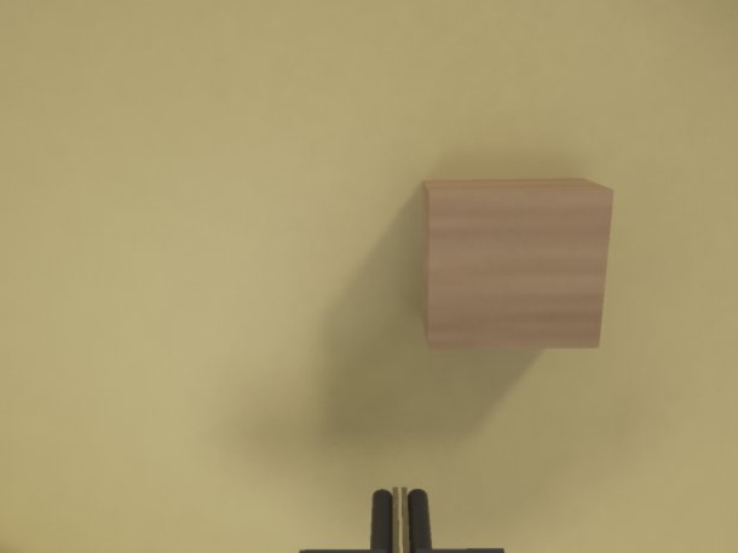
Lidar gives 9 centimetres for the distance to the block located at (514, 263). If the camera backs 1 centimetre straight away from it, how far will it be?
10 centimetres
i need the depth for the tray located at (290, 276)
10.6 centimetres
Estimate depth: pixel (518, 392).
11.1 centimetres
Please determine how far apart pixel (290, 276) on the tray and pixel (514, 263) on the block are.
3.8 centimetres
